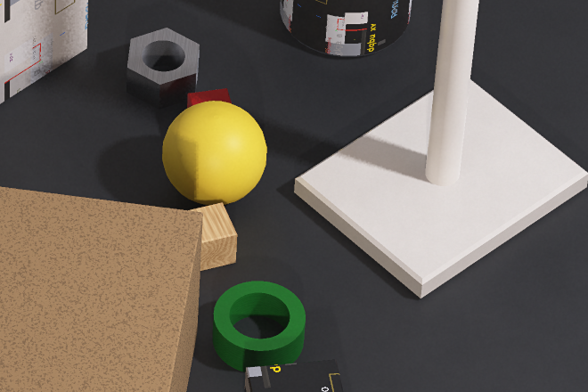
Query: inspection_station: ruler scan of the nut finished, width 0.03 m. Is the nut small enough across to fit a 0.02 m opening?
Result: no
